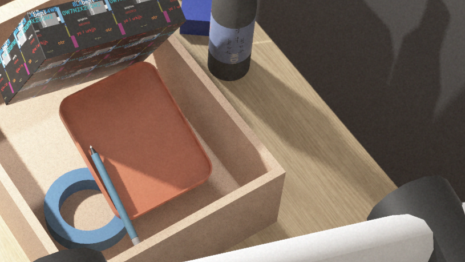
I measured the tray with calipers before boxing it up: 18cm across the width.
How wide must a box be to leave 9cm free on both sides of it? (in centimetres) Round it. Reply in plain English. It works out to 36cm.
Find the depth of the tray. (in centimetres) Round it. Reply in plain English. The camera is 194cm from the tray.
